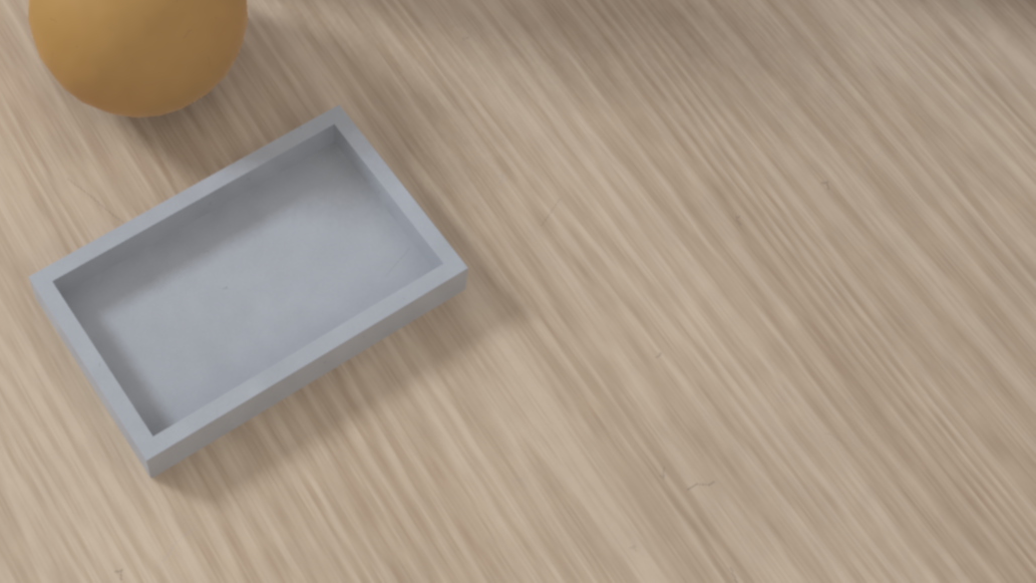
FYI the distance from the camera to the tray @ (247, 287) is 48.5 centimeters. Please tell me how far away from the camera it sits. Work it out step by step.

Distance = 48.5 cm, as given
No estimate is needed, so the answer is 48.5 cm.
